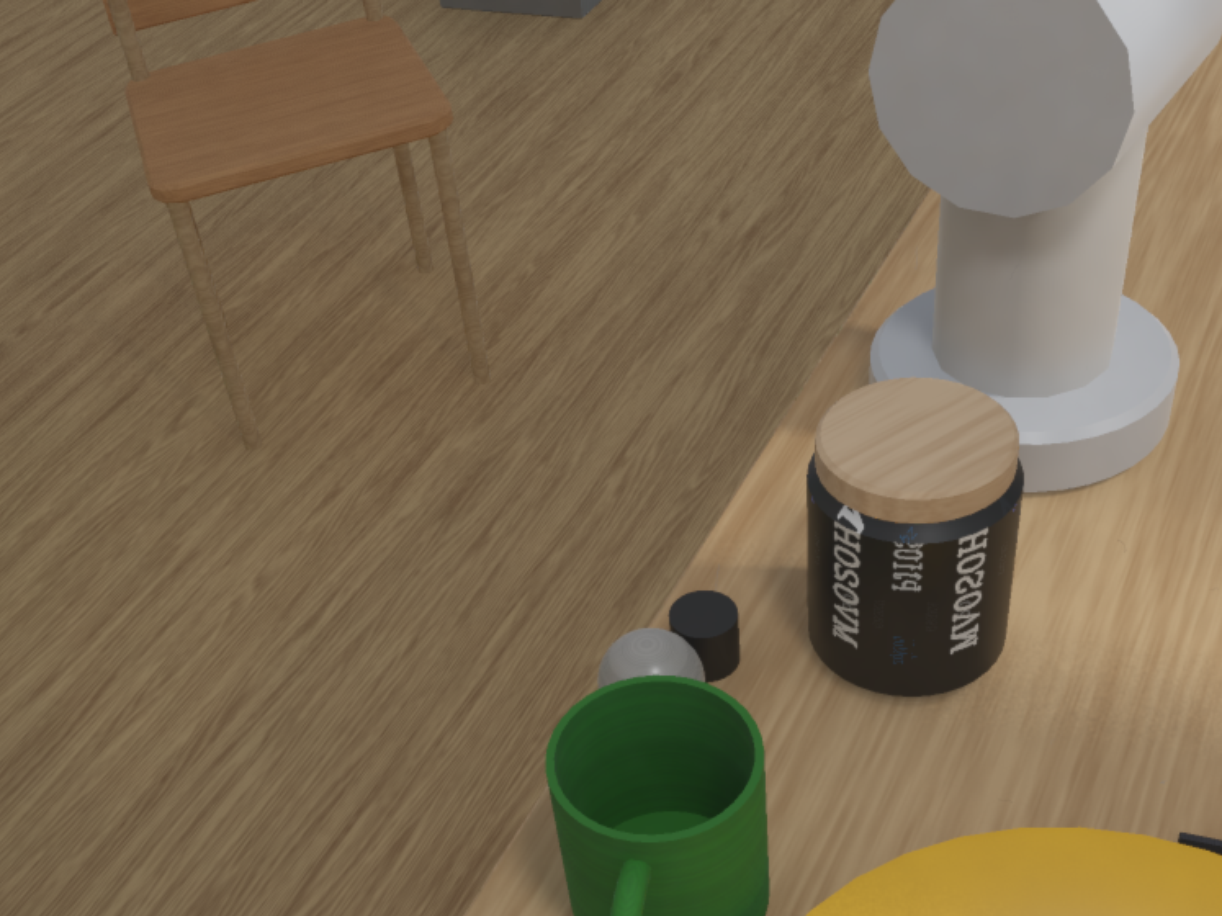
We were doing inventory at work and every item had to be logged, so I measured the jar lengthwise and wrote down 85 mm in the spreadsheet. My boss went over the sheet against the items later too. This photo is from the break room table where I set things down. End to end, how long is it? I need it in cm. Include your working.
Real size ≈ 8.5 cm (given)
Answer: 8.5 cm
